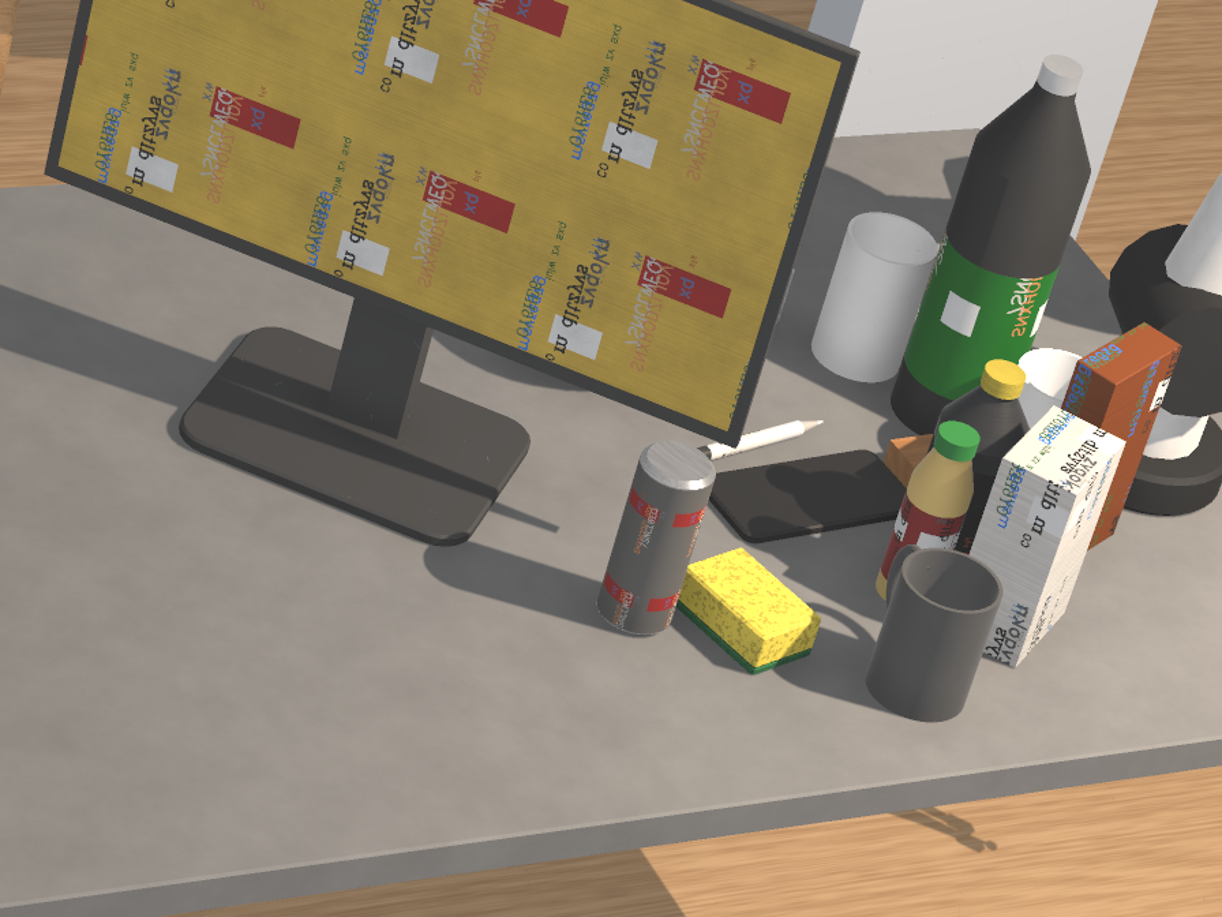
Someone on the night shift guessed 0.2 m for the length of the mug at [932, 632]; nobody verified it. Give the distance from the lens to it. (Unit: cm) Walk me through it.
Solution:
Real size ≈ 11.9 cm
Endpoints: (902, 715), (956, 552)
Size in the image = √((956 − 902)² + (715 − 552)²) = 172 px
Focal length ≈ 5240 px
Distance from the camera = focal length × real size / size in the image = 5240 × 11.9 / 172 = 362.5 cm
